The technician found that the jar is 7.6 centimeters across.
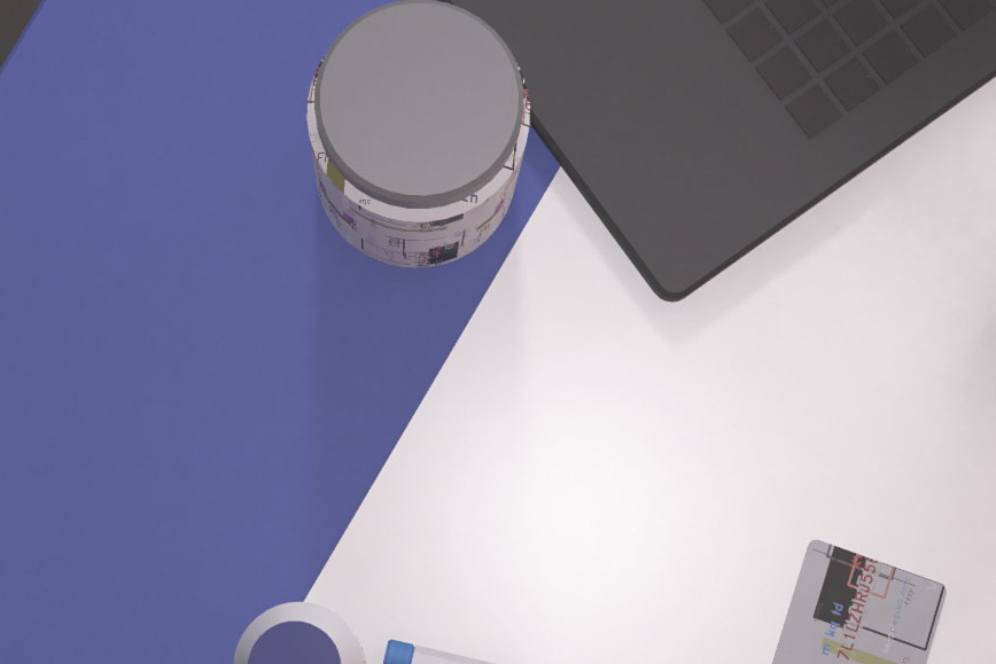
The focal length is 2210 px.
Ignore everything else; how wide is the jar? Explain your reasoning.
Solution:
Actual size = 7.6 cm (from the question)
No estimate is needed, so the answer is 7.6 cm.
